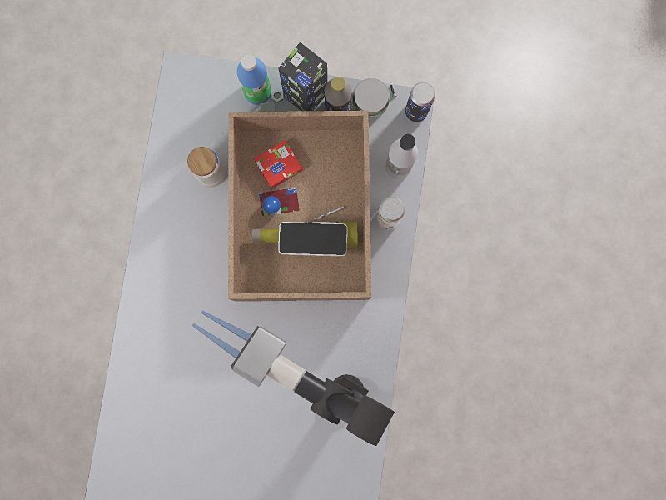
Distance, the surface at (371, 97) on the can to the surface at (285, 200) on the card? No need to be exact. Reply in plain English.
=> Measured in 3D, the distance from the surface at (371, 97) on the can to the surface at (285, 200) on the card is 0.3 m.
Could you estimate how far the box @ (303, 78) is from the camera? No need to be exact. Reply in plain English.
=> The box @ (303, 78) has a depth from the camera of 1.6 m.
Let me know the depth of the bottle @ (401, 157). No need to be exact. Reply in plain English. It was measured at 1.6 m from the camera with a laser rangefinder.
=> The camera is separated from the bottle @ (401, 157) by 1.6 m.
